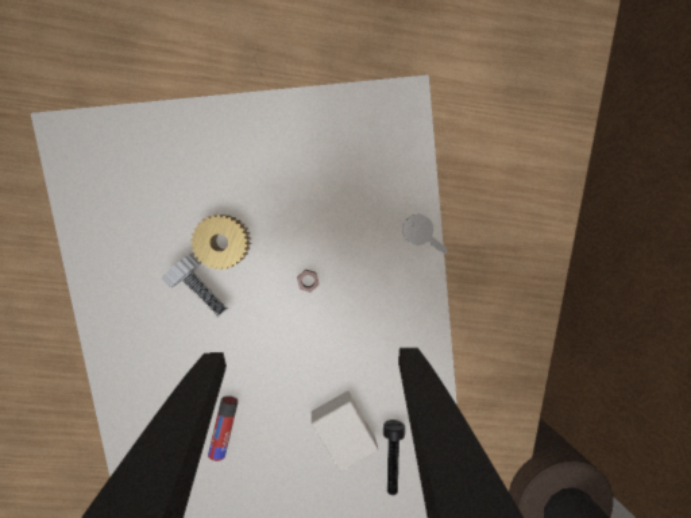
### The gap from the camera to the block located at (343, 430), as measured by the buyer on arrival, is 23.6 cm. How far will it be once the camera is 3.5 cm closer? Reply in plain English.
That would be 20.1 cm.

